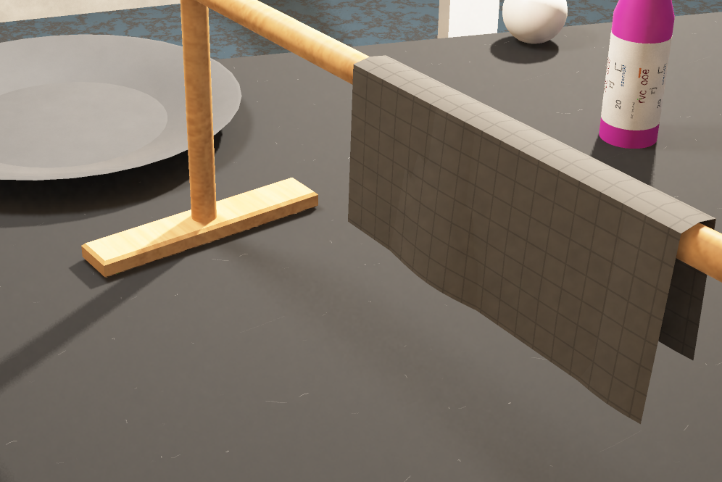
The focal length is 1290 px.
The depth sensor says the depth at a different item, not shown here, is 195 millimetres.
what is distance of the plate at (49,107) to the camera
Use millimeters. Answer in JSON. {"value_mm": 994}
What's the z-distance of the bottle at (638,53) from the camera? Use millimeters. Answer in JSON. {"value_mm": 921}
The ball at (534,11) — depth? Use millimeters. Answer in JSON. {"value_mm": 1103}
